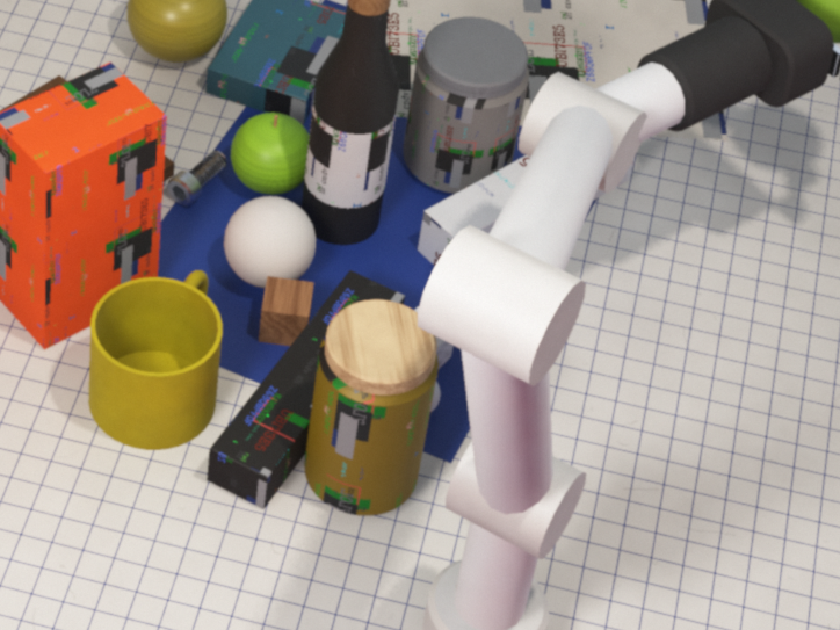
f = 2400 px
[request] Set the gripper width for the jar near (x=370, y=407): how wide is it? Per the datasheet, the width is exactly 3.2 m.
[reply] 3.2 m can't be right. It looks like about 0.07 m.
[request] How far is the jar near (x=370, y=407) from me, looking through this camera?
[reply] 1.53 m.
